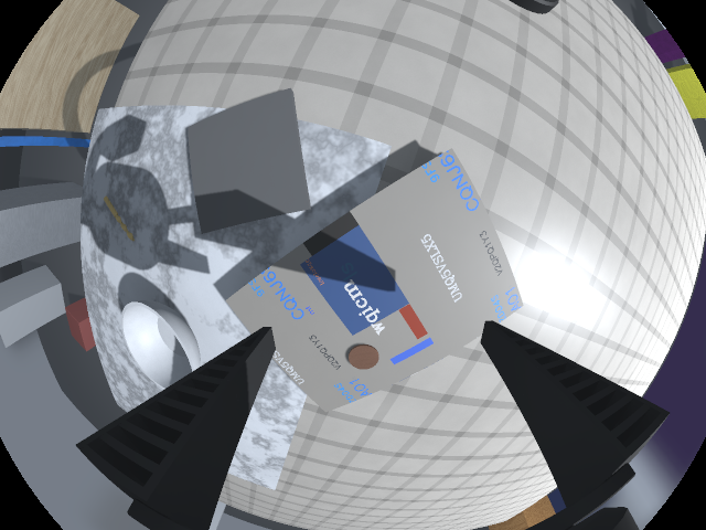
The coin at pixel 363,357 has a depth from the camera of 15.7 cm.
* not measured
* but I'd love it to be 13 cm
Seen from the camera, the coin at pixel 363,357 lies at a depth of 15.7 cm.
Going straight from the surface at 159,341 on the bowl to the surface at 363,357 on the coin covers 20.2 cm.
